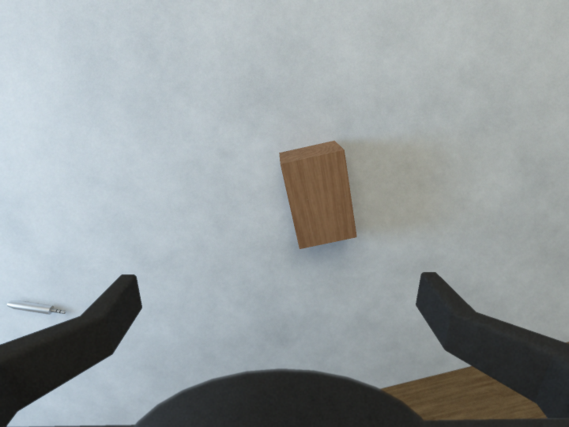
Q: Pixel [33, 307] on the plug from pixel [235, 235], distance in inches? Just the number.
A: 8.6
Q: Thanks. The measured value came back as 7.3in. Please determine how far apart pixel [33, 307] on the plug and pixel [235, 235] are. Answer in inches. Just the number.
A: 7.3
